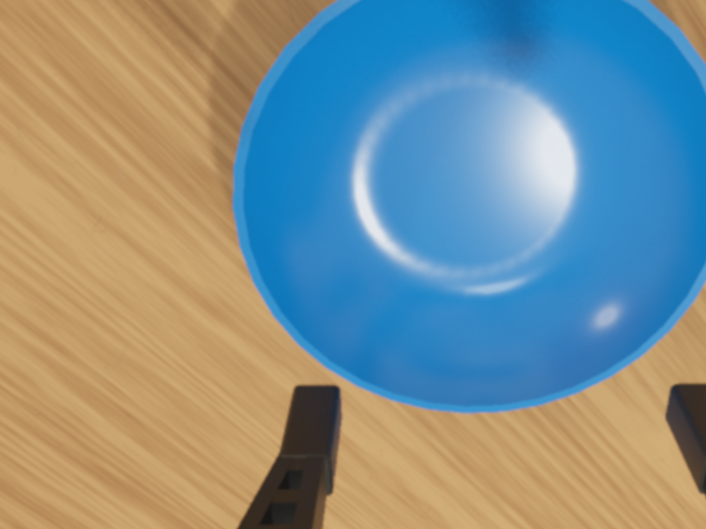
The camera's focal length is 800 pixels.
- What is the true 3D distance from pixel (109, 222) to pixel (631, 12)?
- 179 mm
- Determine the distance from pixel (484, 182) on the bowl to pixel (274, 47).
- 77 mm
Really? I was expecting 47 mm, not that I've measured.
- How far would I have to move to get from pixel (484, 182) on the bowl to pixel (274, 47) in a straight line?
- 77 mm
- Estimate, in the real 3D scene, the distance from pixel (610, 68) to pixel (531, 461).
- 163 mm
